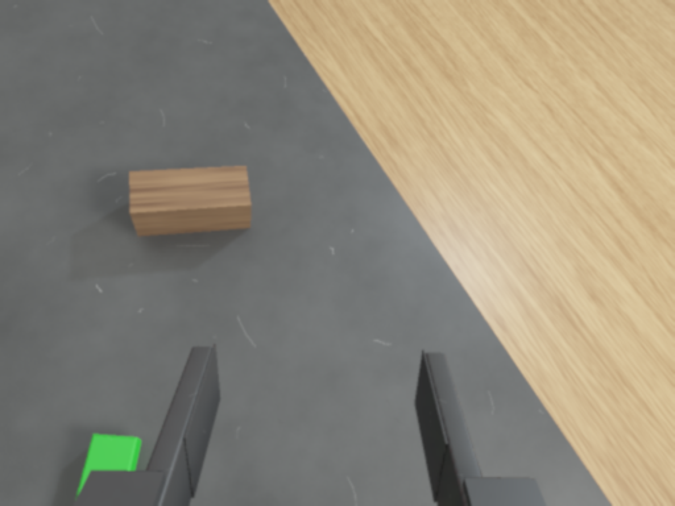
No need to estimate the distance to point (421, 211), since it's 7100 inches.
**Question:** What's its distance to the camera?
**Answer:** It looks closer to 54.9 inches, so I'd double-check that 7100 inches.

